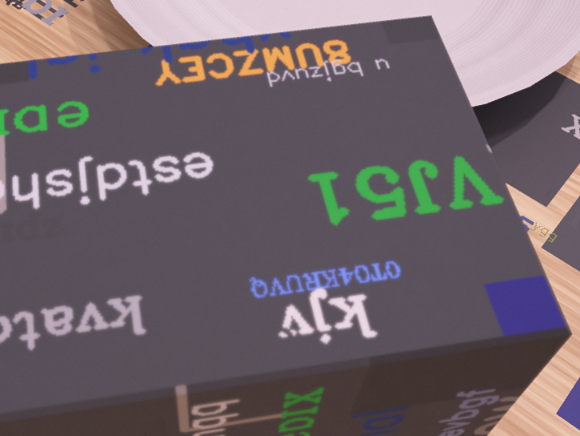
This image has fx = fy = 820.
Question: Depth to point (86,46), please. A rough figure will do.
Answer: 35 centimetres

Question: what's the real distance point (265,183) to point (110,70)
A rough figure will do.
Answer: 3 centimetres

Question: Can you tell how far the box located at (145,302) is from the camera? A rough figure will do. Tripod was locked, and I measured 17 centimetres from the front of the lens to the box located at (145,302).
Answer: 17 centimetres

